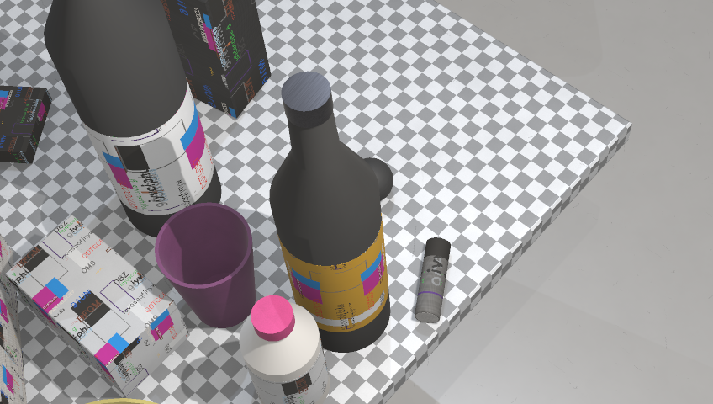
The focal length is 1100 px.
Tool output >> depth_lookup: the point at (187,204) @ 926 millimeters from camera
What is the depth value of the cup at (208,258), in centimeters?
Around 91.5 centimetres.
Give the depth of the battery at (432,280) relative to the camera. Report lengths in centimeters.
Around 89.8 centimetres.
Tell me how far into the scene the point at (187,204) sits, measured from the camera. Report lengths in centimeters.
92.6 centimetres.
